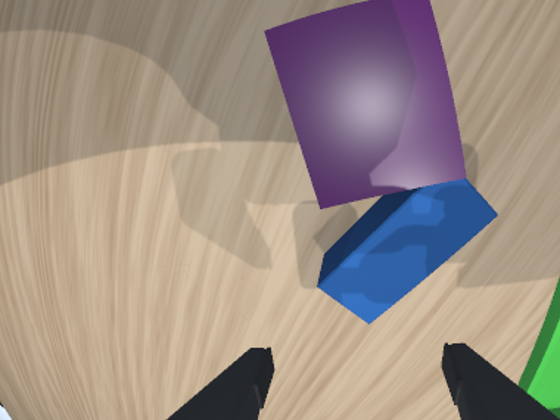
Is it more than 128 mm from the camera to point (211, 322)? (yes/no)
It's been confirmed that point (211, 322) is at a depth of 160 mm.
Yes
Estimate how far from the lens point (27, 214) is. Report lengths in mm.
165
